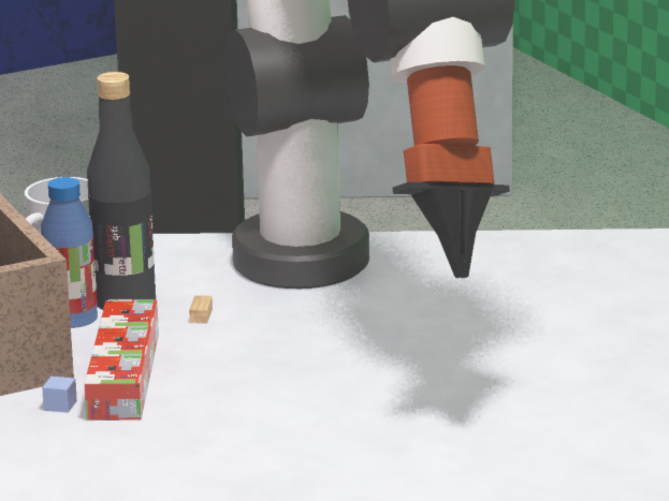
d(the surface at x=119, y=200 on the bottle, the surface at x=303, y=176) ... 0.19 m
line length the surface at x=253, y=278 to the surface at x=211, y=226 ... 1.28 m
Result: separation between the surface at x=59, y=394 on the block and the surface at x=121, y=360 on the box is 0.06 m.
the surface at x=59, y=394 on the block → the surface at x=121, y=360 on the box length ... 0.06 m
